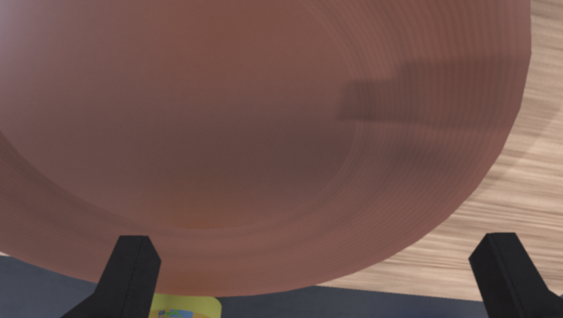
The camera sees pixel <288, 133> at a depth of 16 cm.
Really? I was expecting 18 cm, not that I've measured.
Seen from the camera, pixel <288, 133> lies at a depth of 16 cm.
